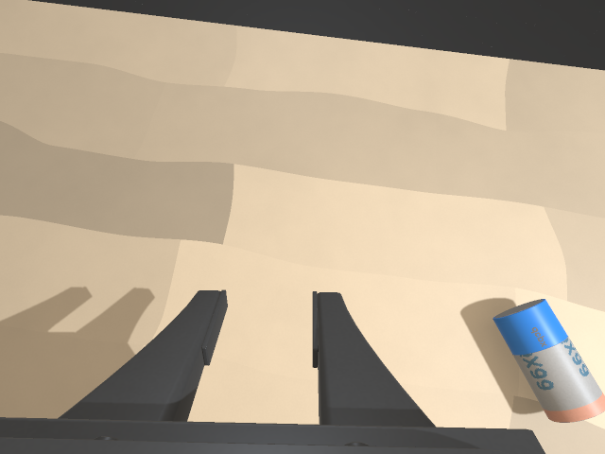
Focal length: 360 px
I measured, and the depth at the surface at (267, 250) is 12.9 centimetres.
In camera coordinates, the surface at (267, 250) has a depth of 12.9 centimetres.
